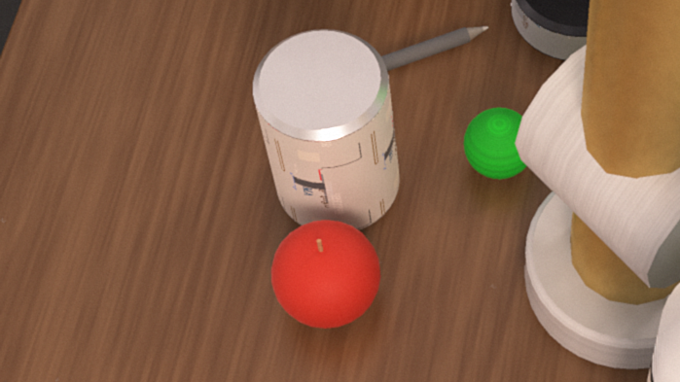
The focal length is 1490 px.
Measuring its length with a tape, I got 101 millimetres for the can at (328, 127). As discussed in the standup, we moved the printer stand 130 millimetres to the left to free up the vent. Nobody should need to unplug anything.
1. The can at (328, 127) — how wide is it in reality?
about 65 millimetres
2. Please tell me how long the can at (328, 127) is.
101 millimetres
